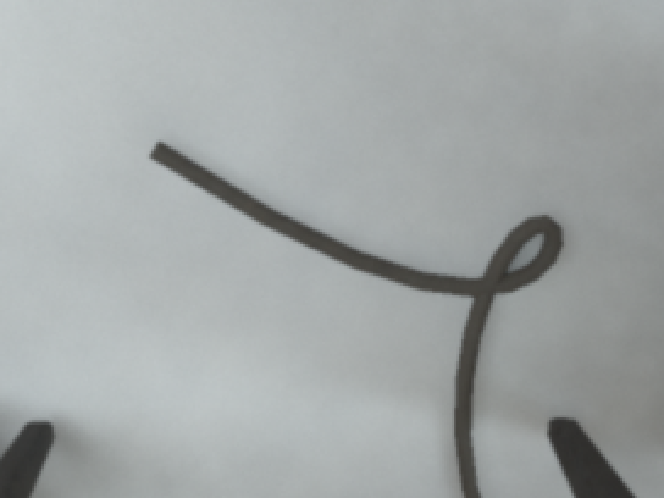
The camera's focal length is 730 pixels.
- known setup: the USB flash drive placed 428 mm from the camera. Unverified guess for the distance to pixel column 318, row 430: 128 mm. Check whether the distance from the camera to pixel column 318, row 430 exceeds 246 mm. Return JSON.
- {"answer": false}
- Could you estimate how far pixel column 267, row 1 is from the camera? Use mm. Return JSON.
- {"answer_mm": 120}
